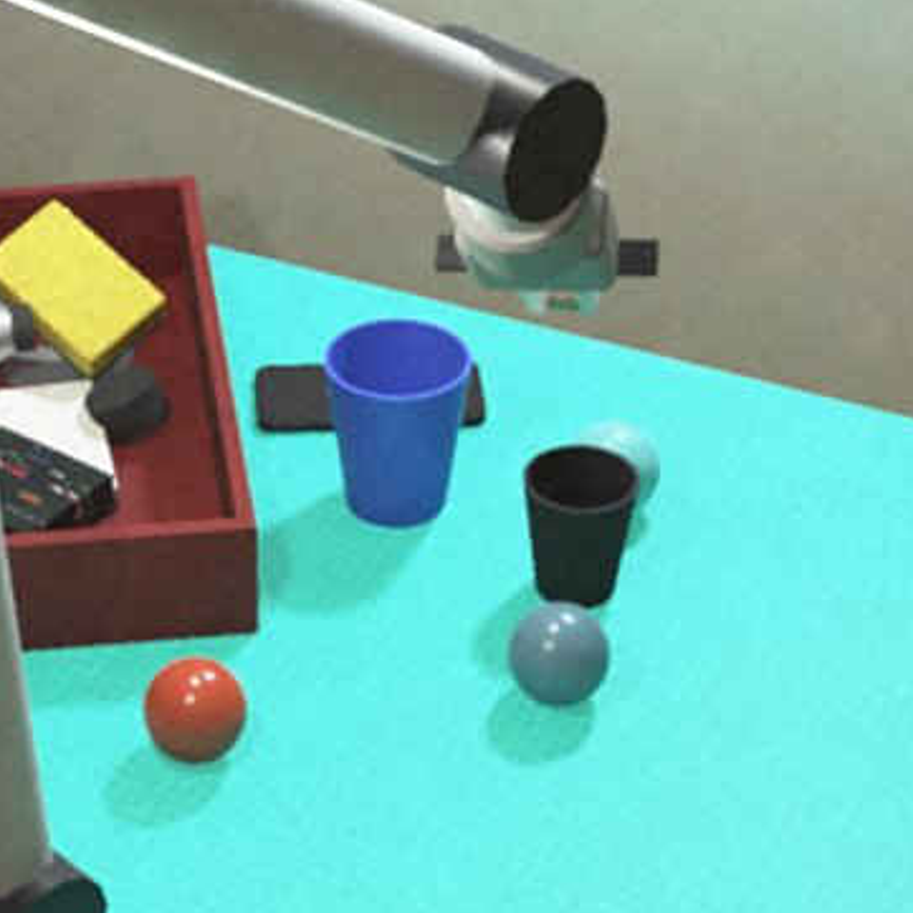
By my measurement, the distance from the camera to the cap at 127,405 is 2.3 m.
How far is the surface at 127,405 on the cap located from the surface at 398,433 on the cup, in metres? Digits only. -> 0.25
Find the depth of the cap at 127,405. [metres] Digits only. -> 2.3
